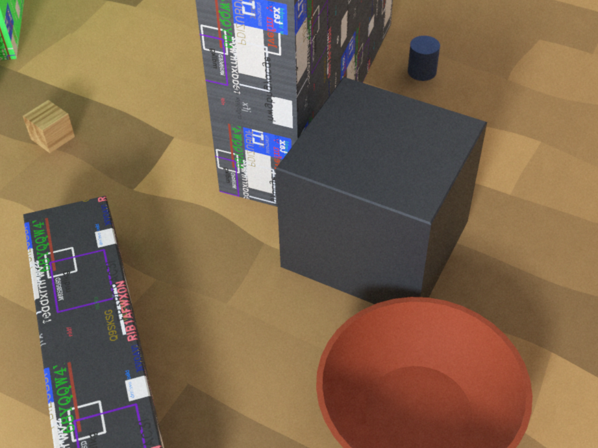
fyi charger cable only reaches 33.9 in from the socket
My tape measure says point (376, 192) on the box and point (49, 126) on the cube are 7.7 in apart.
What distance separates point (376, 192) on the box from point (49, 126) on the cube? 7.7 in
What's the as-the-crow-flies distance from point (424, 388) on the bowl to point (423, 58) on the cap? ~8 in
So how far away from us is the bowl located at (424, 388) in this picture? ~14.4 in
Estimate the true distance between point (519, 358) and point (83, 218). ~7.9 in
